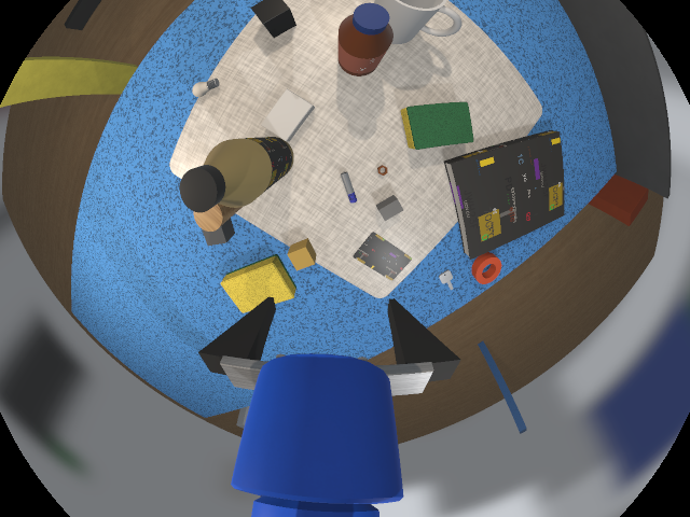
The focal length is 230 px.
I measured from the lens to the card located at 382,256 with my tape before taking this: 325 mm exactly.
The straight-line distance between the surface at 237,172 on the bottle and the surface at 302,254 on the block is 168 mm.
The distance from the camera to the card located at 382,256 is 325 mm.
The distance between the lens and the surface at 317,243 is 313 mm.
